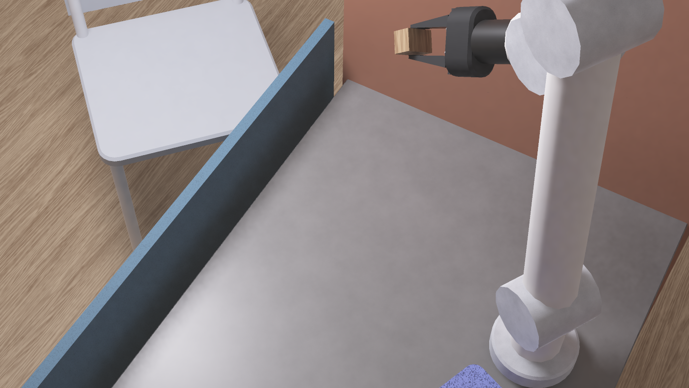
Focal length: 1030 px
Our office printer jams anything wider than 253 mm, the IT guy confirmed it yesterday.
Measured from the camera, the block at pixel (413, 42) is 1564 mm away.
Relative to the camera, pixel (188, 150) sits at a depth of 2826 mm.
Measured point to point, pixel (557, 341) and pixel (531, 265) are 181 mm apart.
